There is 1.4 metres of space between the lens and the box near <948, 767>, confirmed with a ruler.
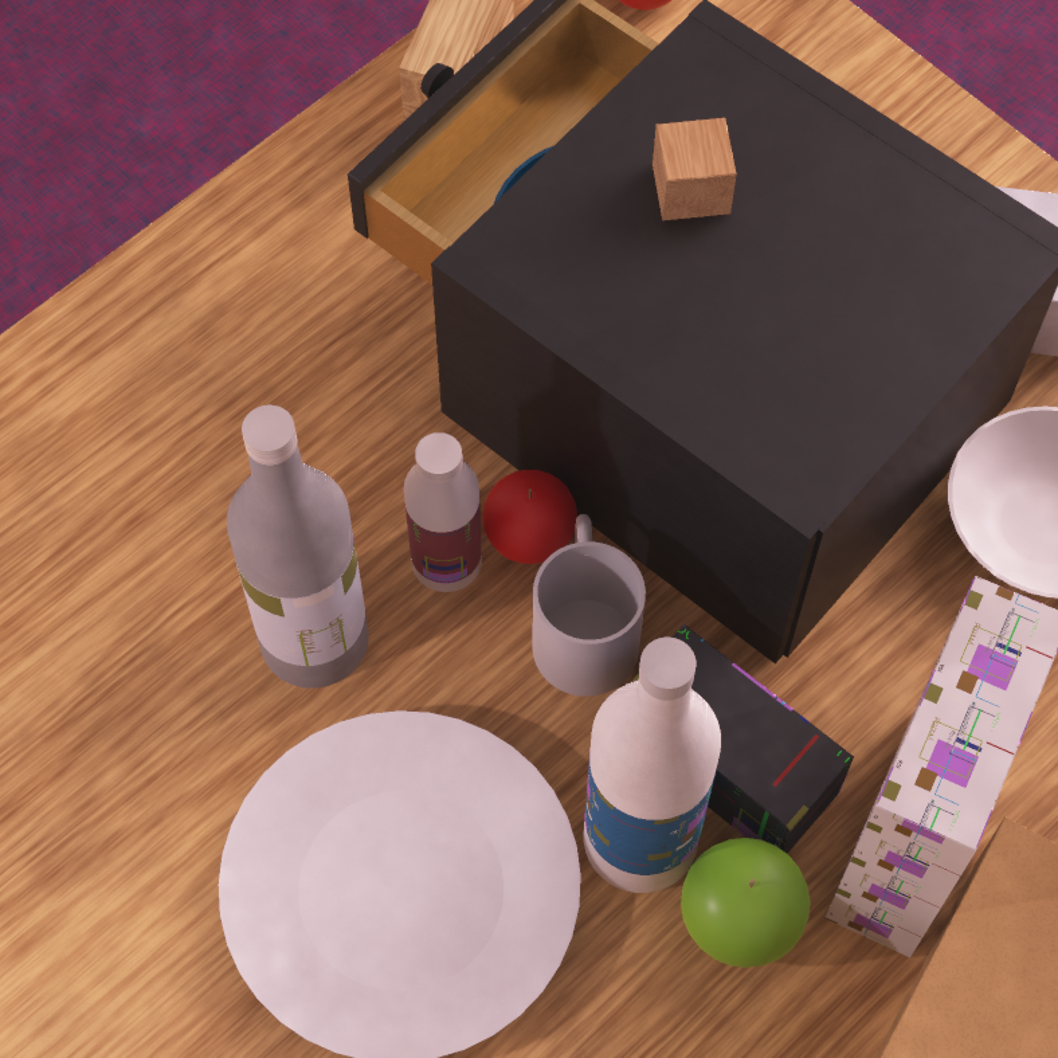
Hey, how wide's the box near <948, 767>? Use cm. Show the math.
Depth ≈ 140.0 cm (given)
Edge pixels: (898, 746), (999, 790)
Size in the image = sqrt((999 - 898)^2 + (790 - 746)^2) = 110 px
Focal length ≈ 2140 px
Real size = depth * size in the image / focal length = 140.0 * 110 / 2140 = 7.2 cm
